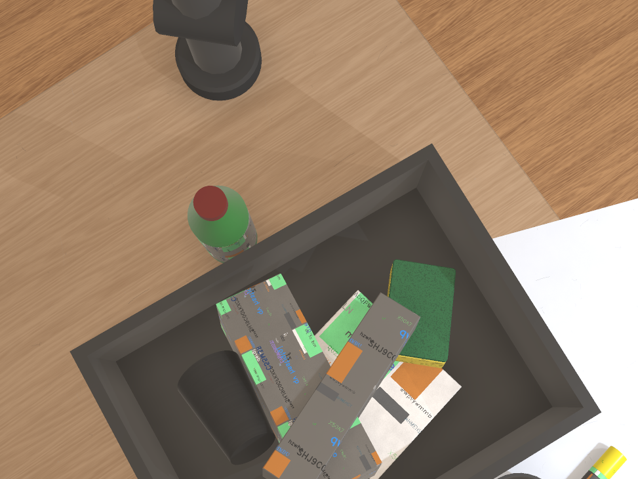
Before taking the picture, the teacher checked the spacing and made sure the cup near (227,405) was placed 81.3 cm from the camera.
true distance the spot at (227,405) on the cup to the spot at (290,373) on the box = 6.4 cm
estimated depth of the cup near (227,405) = 81.3 cm
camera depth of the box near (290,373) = 83 cm
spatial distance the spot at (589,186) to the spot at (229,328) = 110.5 cm
